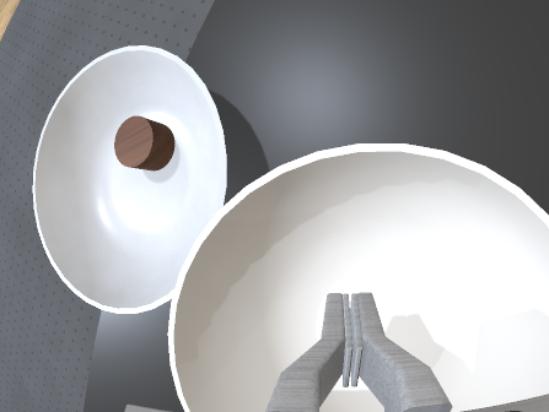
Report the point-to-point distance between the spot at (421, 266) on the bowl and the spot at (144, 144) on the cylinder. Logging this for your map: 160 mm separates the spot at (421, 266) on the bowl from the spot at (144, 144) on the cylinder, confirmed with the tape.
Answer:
160 mm
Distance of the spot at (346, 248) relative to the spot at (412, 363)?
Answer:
99 mm
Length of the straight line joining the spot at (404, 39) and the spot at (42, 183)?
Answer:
240 mm
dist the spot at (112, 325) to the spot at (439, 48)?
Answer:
271 mm
